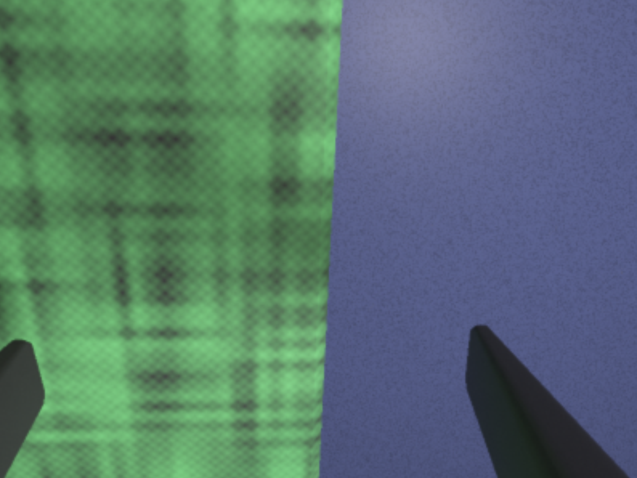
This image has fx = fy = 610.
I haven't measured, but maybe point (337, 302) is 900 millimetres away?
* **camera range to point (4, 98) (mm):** 94
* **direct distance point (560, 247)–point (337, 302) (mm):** 408
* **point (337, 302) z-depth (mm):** 1100
